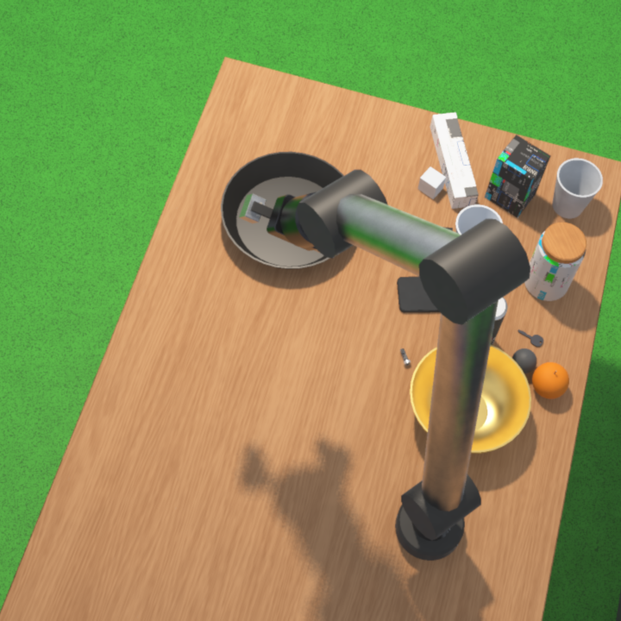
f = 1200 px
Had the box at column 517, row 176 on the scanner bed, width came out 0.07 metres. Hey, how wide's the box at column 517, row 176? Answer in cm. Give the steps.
True size = 7.0 cm (from the question)
No estimate is needed, so the answer is 7.0 cm.
